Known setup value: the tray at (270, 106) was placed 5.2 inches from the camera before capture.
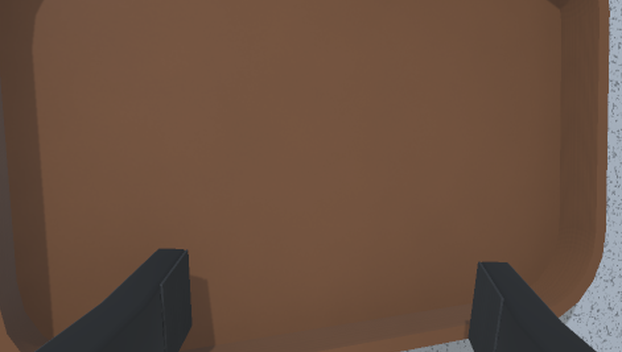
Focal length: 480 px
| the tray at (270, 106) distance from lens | 5.2 inches. |
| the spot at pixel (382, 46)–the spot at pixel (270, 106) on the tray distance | 1.5 inches. |
